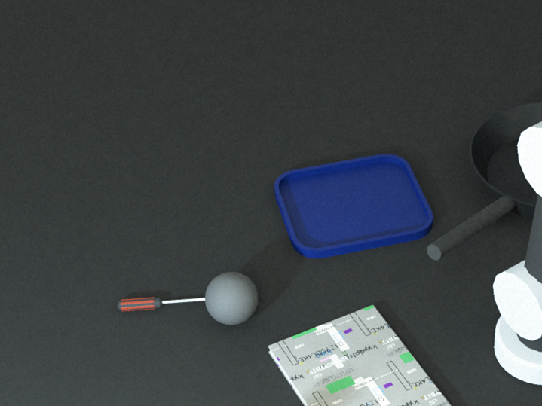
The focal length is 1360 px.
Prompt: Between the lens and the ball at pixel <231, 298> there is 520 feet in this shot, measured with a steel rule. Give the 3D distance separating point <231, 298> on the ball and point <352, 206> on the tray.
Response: 0.9 feet

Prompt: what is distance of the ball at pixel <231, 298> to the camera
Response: About 5.5 feet, going by the photo. Is 520 feet a typo?

